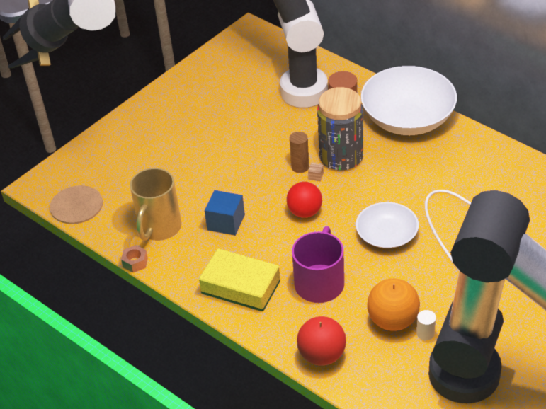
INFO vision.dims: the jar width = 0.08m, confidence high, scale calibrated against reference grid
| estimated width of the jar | 0.08m. |
